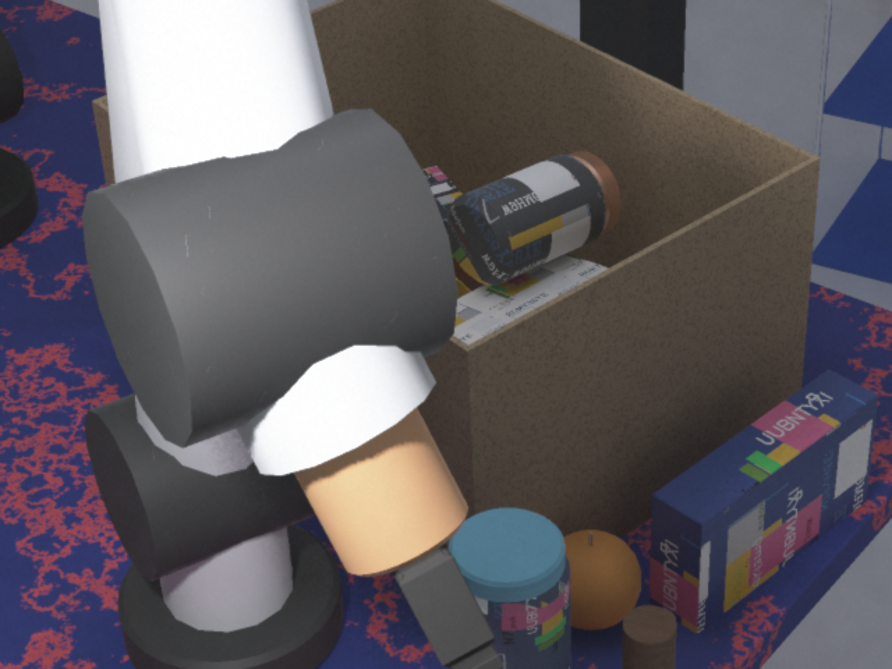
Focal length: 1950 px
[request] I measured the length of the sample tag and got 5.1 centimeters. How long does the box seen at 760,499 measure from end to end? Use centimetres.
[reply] 19.1 centimeters
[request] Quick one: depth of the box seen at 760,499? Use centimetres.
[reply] 120.8 centimeters
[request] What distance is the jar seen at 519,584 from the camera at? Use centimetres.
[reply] 105.1 centimeters
